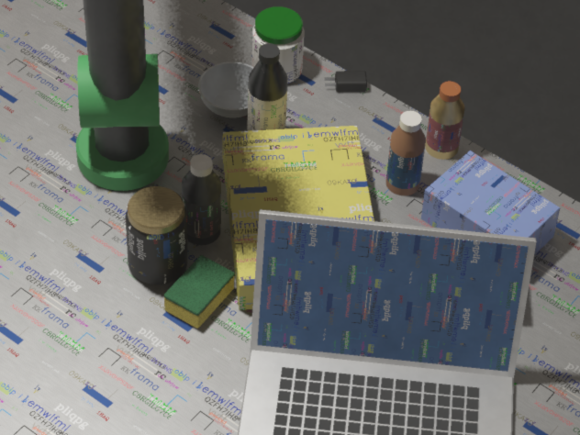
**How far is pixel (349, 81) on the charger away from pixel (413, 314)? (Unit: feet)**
1.7 feet

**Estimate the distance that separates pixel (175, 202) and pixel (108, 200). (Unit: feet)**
0.6 feet

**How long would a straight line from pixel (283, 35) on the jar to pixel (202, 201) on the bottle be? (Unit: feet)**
1.1 feet

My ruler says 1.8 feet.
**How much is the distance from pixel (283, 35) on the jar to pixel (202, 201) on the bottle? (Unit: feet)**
1.8 feet

